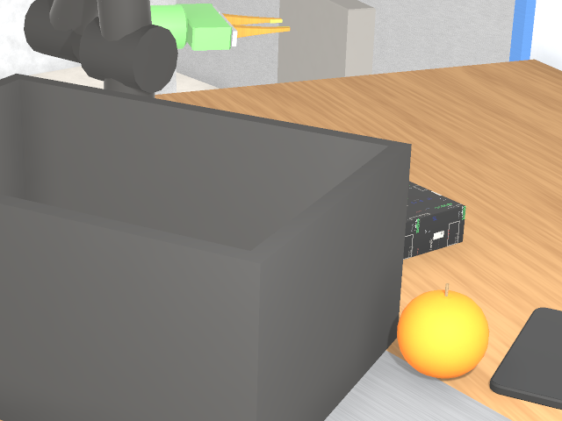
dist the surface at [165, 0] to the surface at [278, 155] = 211 cm
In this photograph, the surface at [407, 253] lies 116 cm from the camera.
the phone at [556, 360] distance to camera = 97 cm
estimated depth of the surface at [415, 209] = 118 cm
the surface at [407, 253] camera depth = 116 cm
